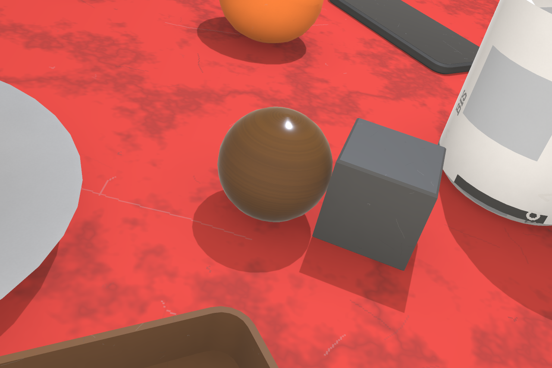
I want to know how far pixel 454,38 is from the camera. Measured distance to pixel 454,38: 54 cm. 54 cm
